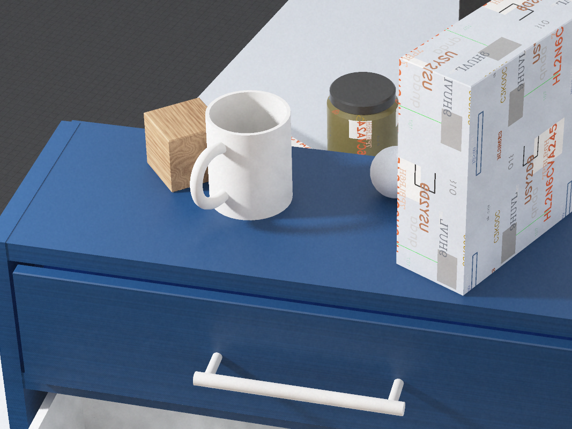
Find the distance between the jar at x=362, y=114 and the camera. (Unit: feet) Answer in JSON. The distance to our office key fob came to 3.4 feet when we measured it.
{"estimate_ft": 7.7}

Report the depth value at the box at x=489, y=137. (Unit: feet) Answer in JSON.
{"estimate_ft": 4.7}

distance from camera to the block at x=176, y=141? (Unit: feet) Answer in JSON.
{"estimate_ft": 5.3}

